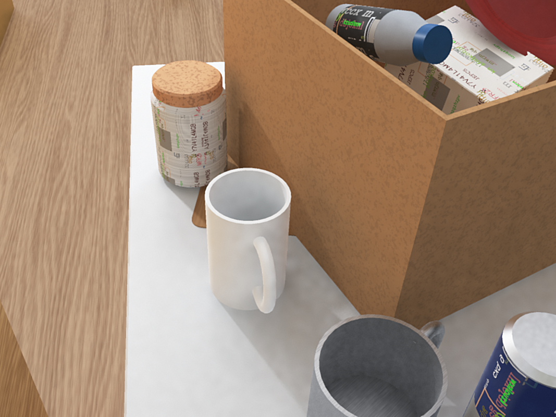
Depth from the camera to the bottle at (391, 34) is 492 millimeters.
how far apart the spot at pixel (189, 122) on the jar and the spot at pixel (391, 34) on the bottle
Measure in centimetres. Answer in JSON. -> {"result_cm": 20.5}
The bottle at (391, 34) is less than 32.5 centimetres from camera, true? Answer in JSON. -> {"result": false}
